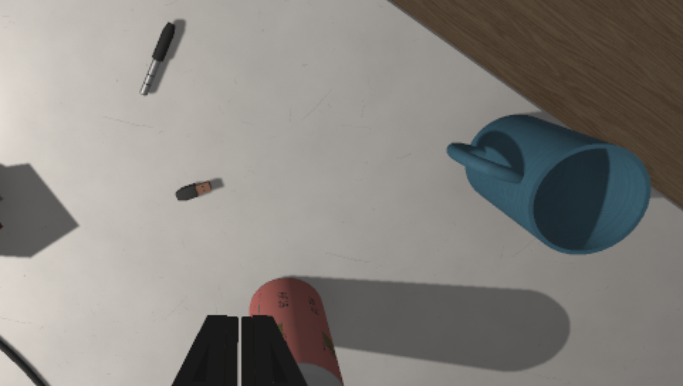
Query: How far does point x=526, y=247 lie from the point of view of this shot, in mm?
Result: 476 mm from the camera.
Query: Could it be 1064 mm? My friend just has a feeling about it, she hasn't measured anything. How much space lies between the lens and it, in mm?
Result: Roughly 476 mm.
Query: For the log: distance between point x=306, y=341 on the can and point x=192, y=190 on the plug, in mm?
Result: Close to 146 mm.
